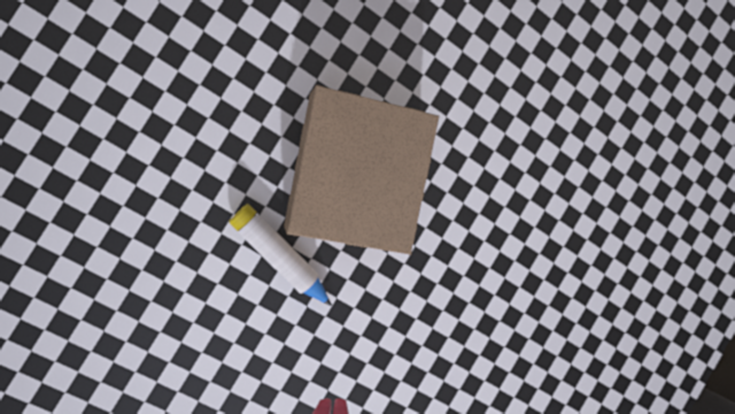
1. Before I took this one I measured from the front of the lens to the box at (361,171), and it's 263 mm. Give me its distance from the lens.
263 mm
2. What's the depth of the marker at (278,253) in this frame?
277 mm
